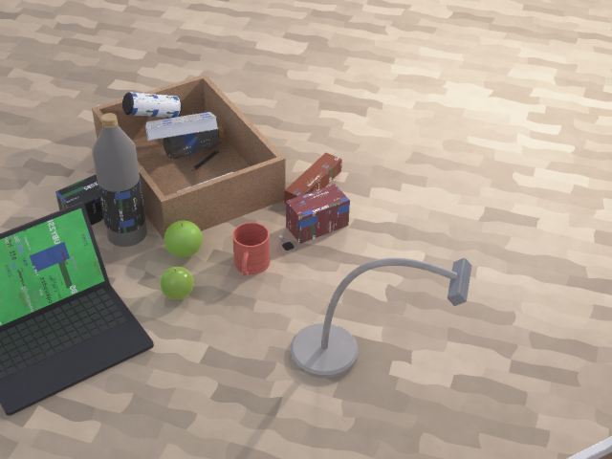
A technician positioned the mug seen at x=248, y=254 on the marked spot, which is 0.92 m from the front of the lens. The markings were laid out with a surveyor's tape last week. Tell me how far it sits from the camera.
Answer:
0.92 m
